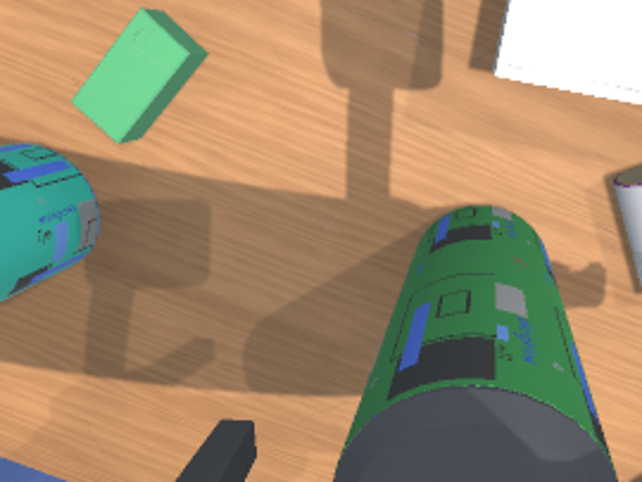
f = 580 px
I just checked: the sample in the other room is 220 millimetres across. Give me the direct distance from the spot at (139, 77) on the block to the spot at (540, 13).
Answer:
Around 142 millimetres, point to point.
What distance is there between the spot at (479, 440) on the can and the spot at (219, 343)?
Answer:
My estimate is 183 millimetres.
